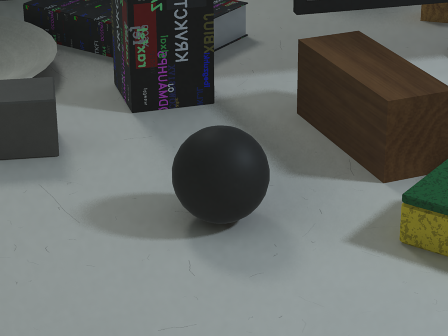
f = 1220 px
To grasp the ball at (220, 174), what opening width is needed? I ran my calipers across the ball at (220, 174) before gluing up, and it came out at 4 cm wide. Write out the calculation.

Real size = 4.0 cm (as stated)
There's nothing to calculate: the width is 4.0 cm.
